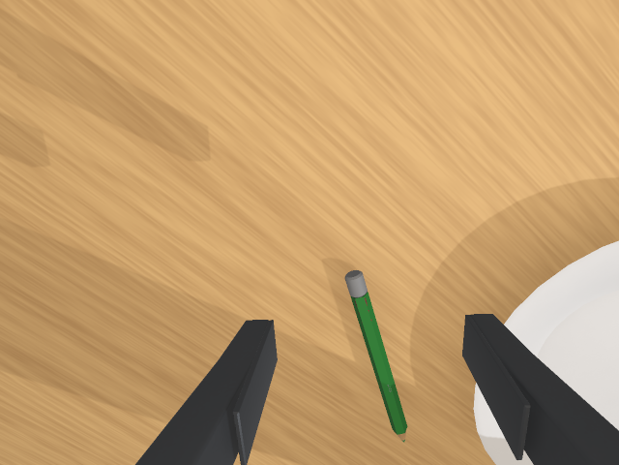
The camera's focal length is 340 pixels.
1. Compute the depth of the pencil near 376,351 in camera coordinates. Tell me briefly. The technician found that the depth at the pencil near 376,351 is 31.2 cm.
Measured from the camera, the pencil near 376,351 is 31.2 cm away.
